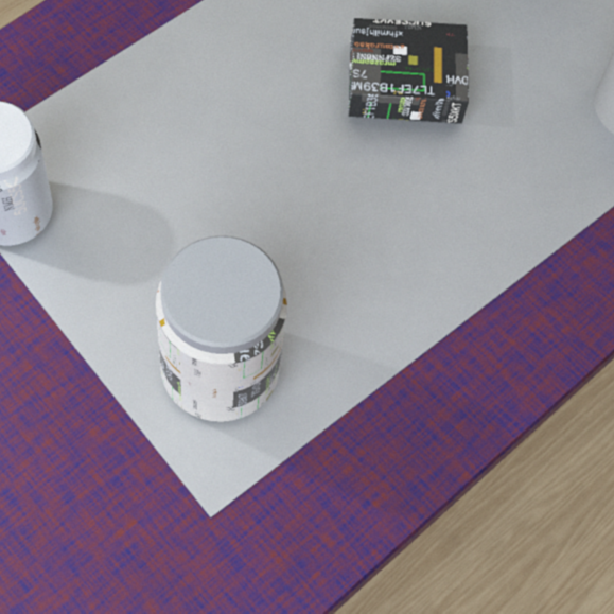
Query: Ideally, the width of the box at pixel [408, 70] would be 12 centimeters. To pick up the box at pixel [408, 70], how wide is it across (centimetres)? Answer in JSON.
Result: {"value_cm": 8.9}
